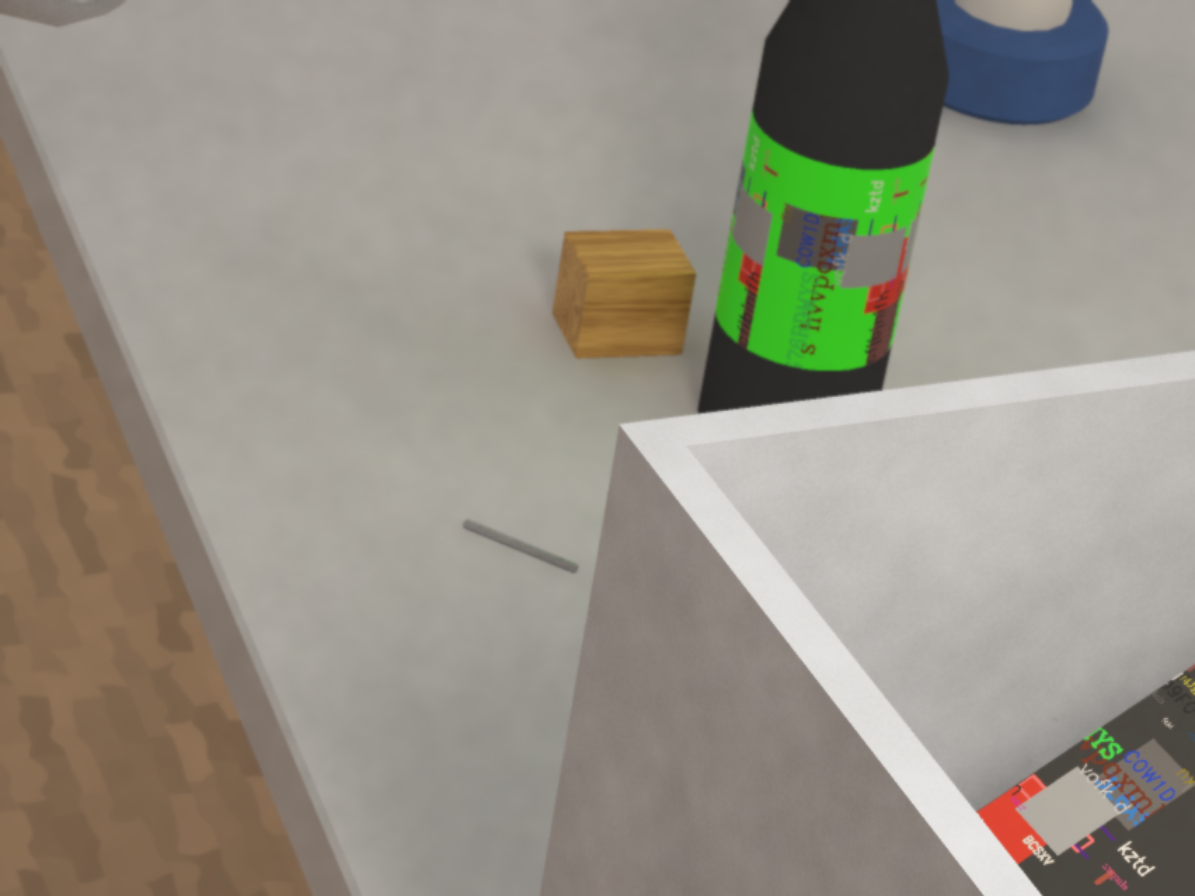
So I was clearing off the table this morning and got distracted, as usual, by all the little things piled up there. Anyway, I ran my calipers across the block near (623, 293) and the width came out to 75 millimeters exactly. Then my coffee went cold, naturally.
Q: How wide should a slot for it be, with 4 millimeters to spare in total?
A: 79 millimeters.
